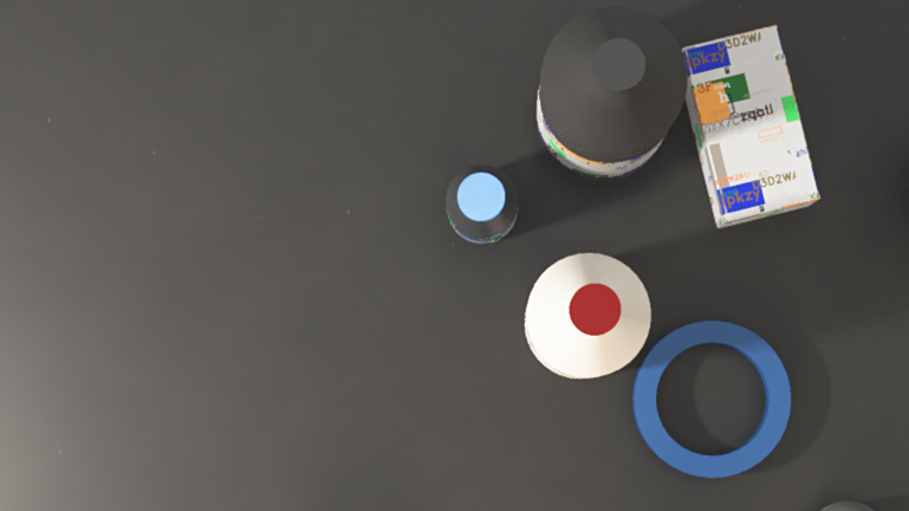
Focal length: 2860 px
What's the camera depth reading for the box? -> around 1.87 m
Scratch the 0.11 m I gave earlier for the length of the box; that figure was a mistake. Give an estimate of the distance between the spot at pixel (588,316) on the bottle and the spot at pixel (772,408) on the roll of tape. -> around 0.31 m
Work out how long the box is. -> around 0.12 m
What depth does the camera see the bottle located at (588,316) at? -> around 1.64 m
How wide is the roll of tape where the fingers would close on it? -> around 0.1 m
